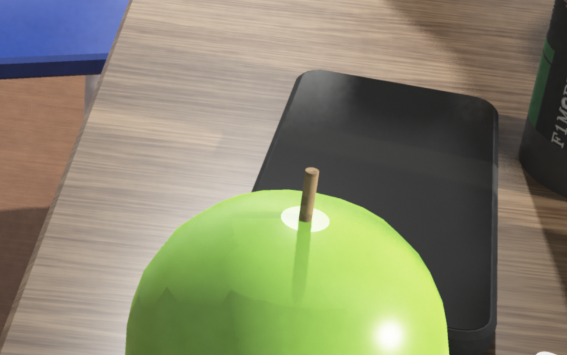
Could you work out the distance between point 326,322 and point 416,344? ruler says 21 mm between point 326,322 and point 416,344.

21 mm

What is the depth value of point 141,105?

425 mm

